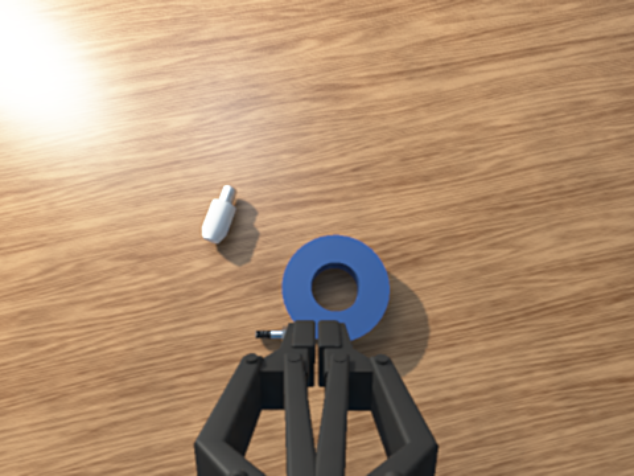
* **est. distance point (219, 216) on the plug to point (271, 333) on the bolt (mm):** 87
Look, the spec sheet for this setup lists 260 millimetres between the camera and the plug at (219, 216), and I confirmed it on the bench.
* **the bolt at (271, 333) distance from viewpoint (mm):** 246
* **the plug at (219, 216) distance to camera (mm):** 260
